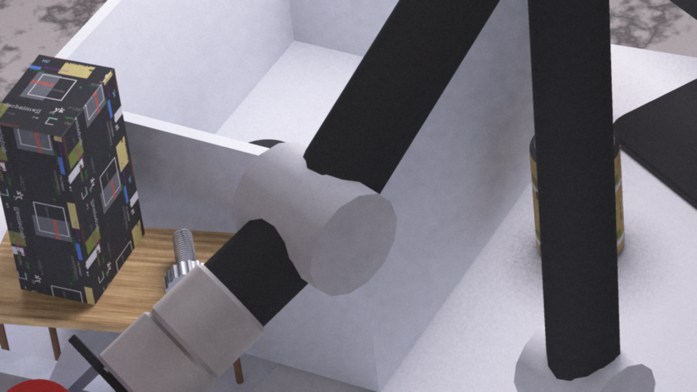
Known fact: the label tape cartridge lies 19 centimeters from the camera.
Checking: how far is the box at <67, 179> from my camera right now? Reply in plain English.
The distance between the lens and the box at <67, 179> is 215 centimeters.
